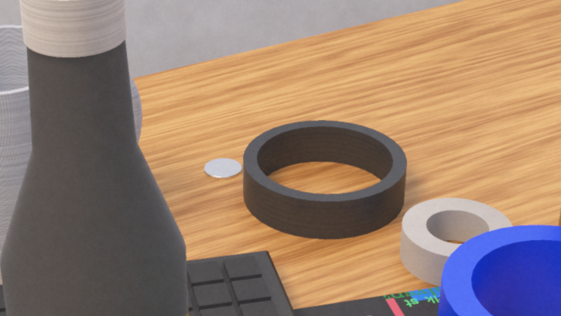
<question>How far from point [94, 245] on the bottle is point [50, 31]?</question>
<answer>67mm.</answer>
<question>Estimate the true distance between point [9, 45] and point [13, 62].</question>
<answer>10mm.</answer>
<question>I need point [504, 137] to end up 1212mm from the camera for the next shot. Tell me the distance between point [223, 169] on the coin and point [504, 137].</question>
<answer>178mm.</answer>
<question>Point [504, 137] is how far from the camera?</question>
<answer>742mm.</answer>
